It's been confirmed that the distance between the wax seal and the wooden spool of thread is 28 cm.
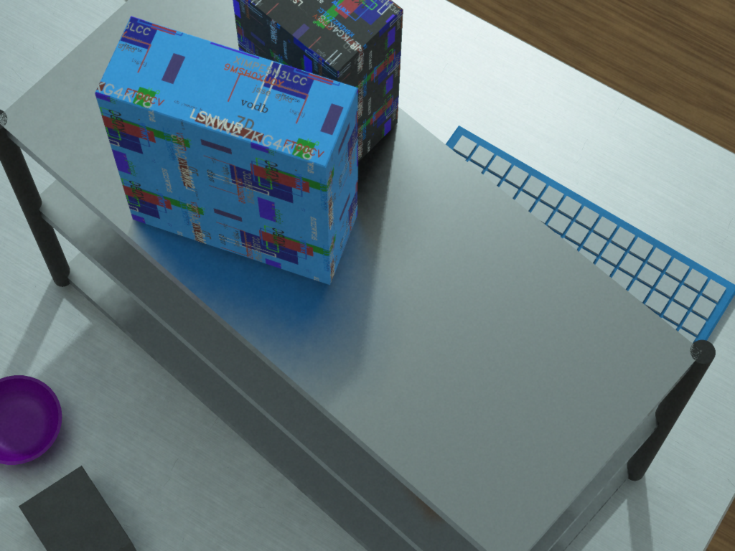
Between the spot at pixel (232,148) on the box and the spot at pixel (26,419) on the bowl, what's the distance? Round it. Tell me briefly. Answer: Roughly 54 cm in a straight line.
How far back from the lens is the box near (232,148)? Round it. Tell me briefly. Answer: 105 cm or so.
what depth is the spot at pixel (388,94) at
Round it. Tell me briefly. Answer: Estimated at 120 cm.
